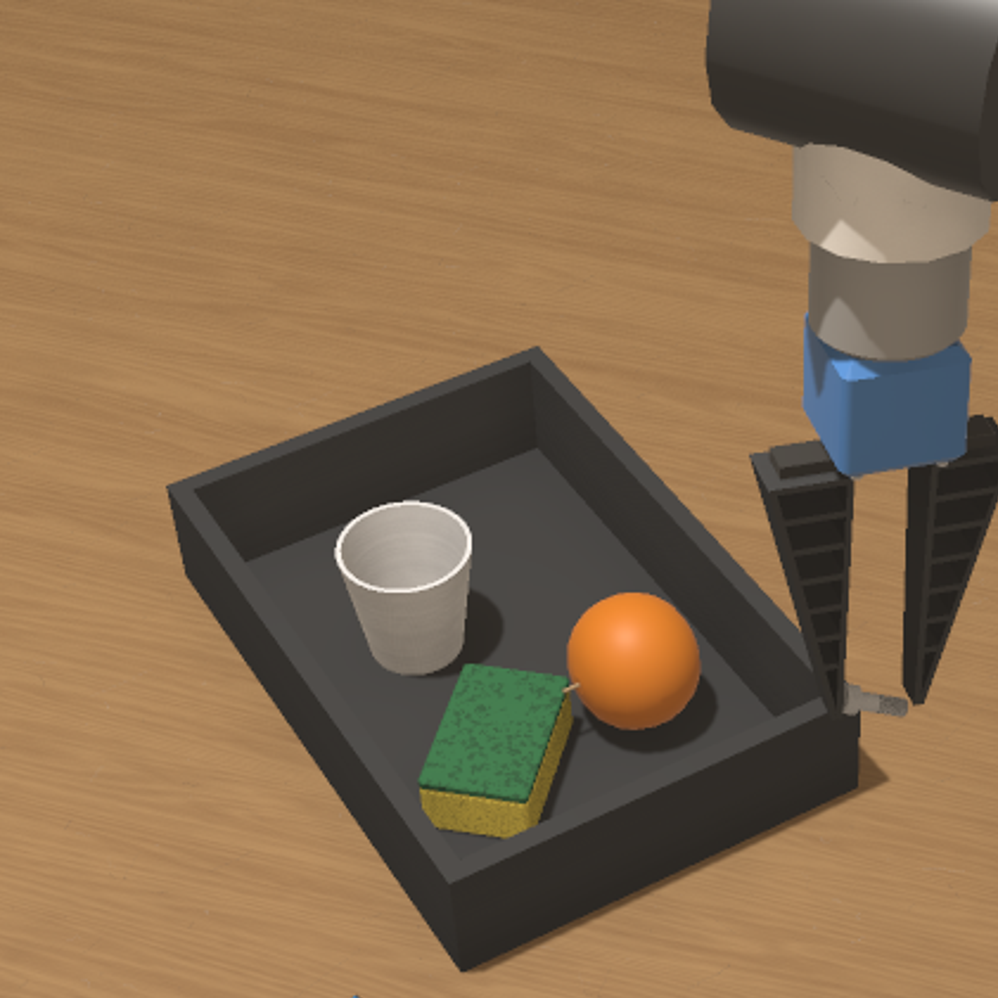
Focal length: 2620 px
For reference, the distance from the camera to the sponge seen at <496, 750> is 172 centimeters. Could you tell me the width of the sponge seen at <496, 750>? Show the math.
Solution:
Depth ≈ 172.0 cm (as stated)
Edges: (440, 731), (552, 770)
Apparent size = sqrt((552 - 440)^2 + (770 - 731)^2) = 119 px
Actual size = depth * apparent size / focal length = 172.0 * 119 / 2620 = 7.8 cm
